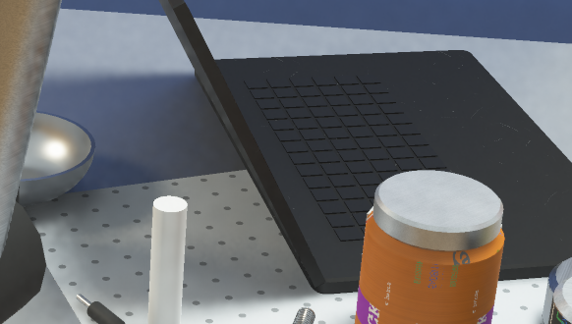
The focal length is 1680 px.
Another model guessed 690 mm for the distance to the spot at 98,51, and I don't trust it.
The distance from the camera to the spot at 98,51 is 1406 mm.
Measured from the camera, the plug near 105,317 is 1016 mm away.
